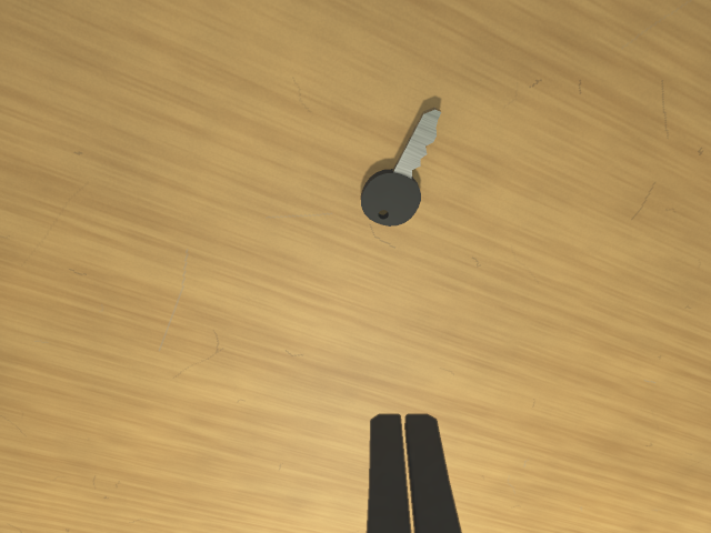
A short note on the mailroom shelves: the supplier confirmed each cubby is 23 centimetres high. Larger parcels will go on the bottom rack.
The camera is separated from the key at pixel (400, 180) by 21 centimetres.
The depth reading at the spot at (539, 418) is 29.4 centimetres.
